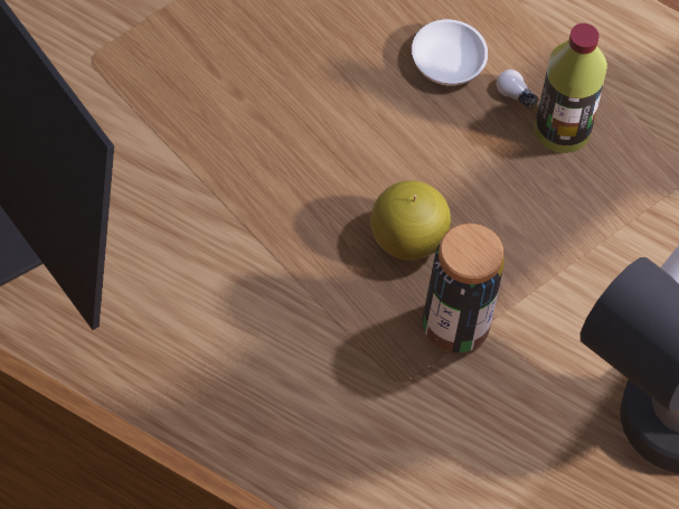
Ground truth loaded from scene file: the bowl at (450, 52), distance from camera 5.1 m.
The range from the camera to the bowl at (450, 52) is 5.1 m.
